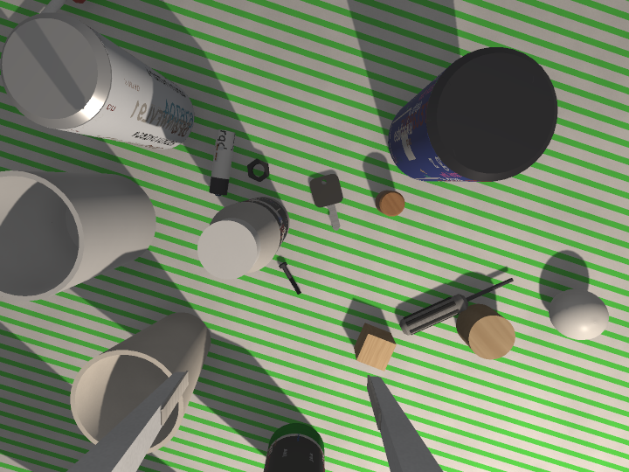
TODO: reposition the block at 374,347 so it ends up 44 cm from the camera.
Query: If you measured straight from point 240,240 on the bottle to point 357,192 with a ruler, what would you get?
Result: 15 cm.
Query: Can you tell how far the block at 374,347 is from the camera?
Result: 31.5 cm.
